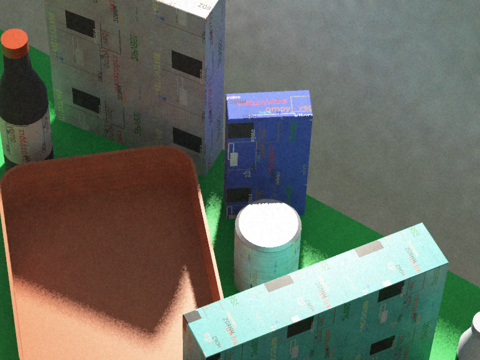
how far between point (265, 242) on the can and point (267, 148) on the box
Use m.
0.12 meters
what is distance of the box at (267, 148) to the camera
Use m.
1.98 meters
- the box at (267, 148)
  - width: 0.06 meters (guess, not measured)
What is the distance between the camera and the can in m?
1.93 meters
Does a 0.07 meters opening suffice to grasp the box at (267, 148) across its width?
nope
